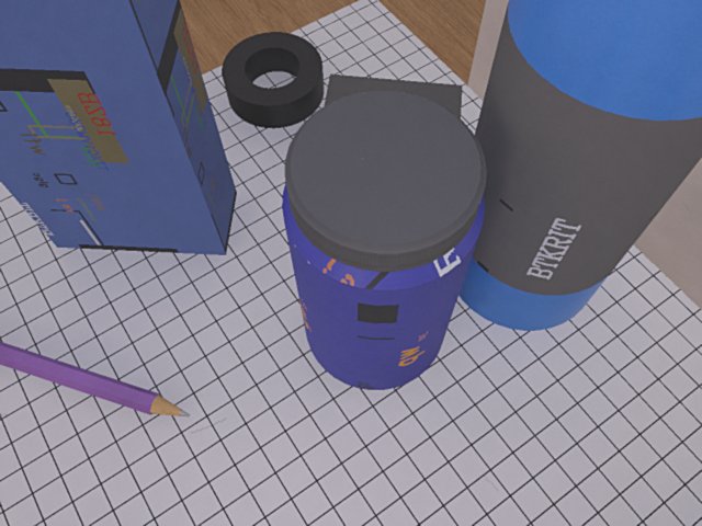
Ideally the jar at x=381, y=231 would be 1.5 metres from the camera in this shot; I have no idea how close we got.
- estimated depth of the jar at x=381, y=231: 0.17 metres
